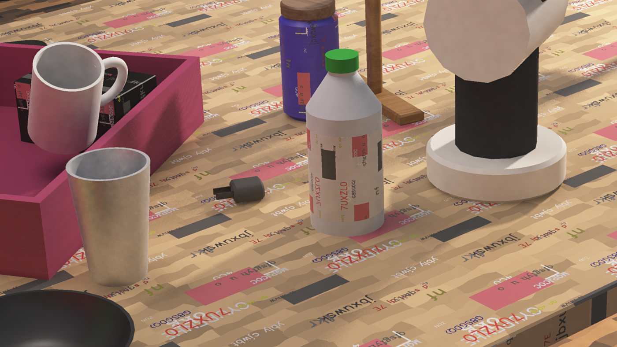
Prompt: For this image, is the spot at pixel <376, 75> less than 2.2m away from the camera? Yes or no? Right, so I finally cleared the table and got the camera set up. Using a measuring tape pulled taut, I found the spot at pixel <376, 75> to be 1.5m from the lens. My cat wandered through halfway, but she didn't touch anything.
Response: Yes.

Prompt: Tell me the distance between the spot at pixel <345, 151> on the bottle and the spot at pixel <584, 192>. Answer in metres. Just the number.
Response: 0.2

